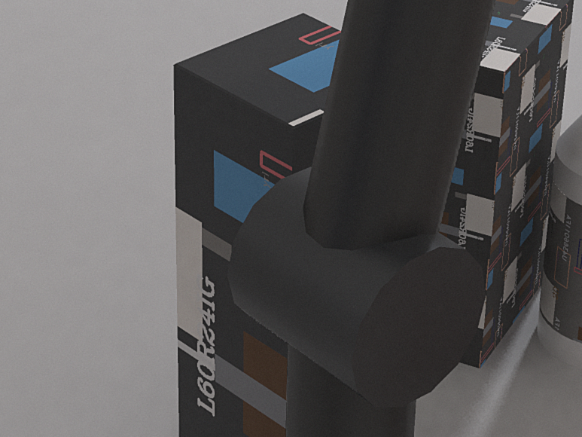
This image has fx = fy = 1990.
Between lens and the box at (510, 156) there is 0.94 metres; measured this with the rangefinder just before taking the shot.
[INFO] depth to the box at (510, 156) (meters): 0.94
